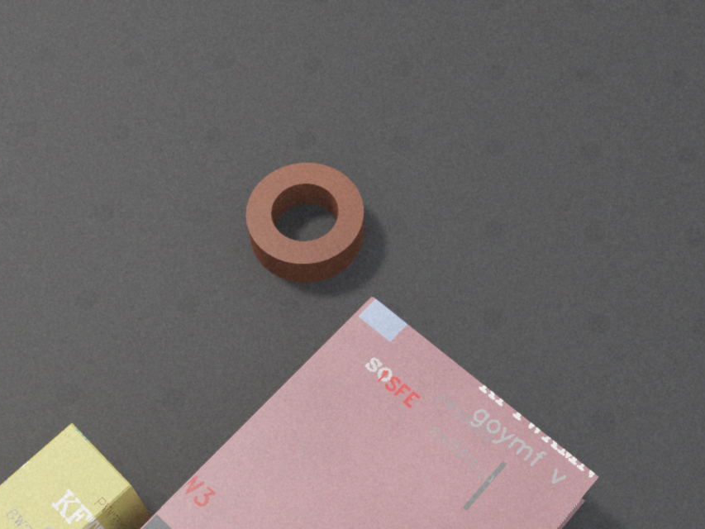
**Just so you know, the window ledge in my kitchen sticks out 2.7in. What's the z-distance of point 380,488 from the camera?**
Roughly 17.3in

